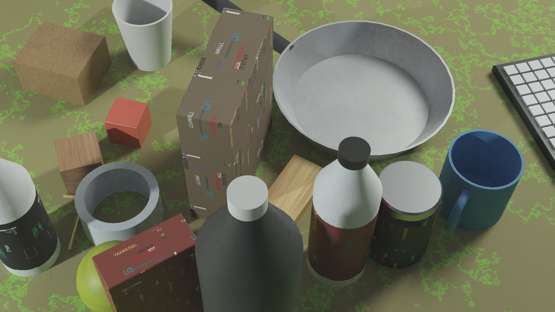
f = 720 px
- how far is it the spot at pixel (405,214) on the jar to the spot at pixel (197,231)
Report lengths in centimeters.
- 25.9 cm.
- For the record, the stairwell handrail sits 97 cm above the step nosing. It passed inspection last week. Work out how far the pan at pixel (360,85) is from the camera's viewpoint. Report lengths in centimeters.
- 99.7 cm.
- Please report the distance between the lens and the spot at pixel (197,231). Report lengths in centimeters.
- 85.8 cm.
